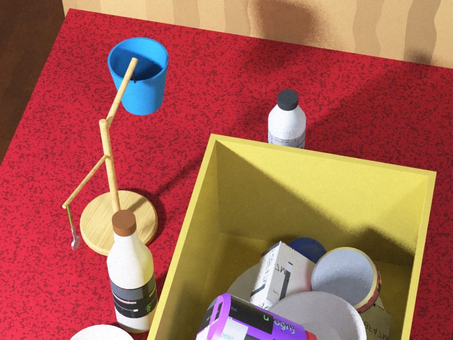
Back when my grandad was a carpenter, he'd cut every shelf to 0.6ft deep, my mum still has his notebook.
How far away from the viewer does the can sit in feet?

Approximately 5.1ft

